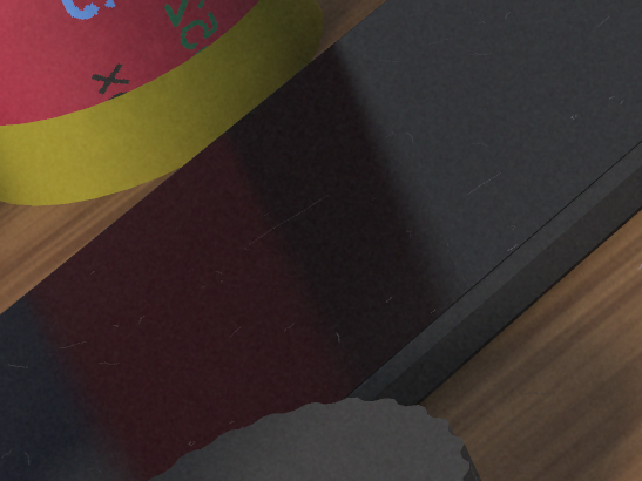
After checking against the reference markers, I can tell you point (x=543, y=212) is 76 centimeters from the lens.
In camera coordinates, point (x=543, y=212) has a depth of 76 centimeters.
